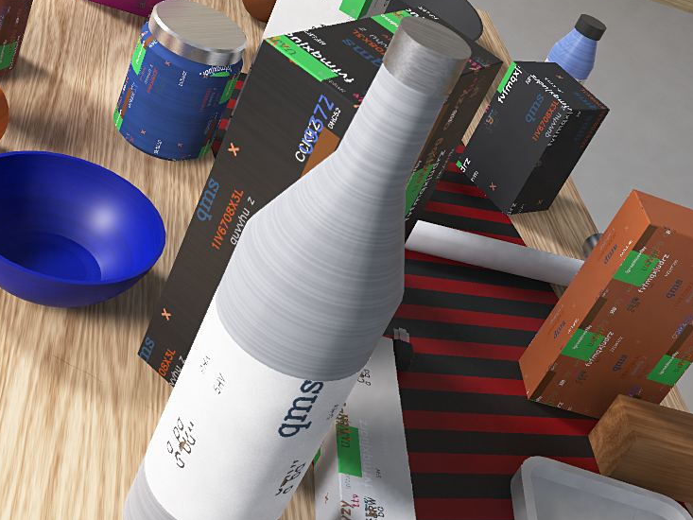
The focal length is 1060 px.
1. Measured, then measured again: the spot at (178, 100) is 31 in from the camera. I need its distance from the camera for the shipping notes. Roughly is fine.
31 in
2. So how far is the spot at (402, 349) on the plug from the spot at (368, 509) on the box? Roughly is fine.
7 in
